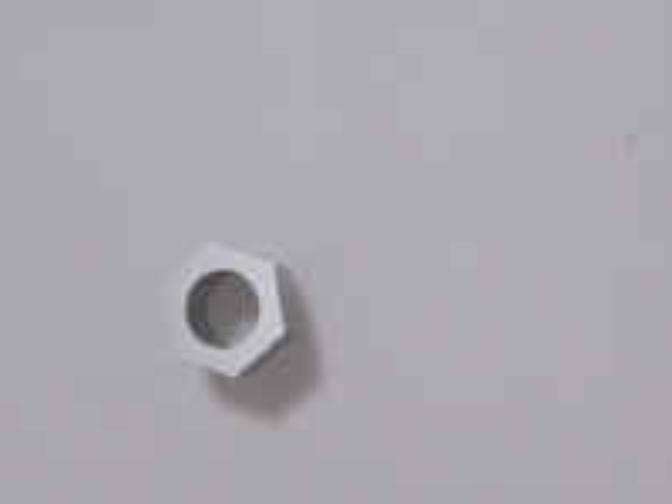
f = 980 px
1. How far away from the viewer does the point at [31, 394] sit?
14.5 centimetres.
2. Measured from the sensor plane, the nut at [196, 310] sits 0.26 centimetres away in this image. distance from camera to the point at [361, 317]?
13.5 centimetres from the camera.
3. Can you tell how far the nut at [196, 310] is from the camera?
About 13.5 centimetres, going by the photo. Is 0.26 centimetres a typo?
